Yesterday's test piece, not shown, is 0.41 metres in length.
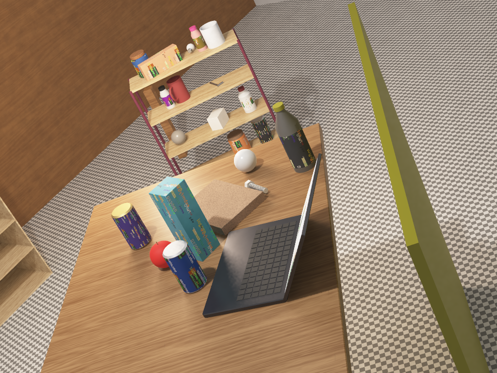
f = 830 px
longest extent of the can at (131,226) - 0.13 metres
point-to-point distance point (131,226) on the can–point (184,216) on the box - 0.26 metres
